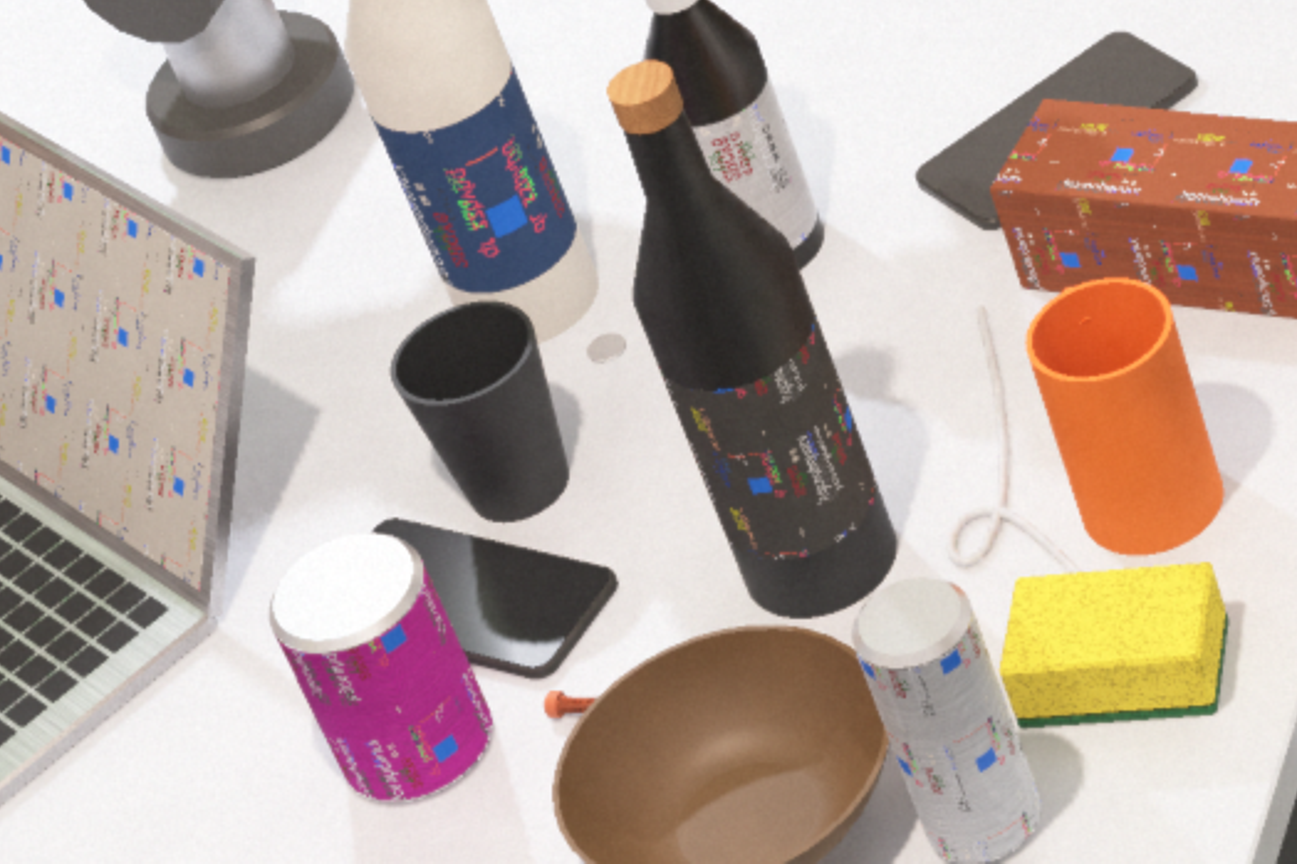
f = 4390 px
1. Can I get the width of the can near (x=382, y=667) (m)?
About 0.07 metres.
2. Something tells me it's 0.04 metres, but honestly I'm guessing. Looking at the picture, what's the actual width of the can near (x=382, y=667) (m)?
0.07 metres, roughly.
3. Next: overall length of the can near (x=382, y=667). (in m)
Somewhere around 0.13 metres.
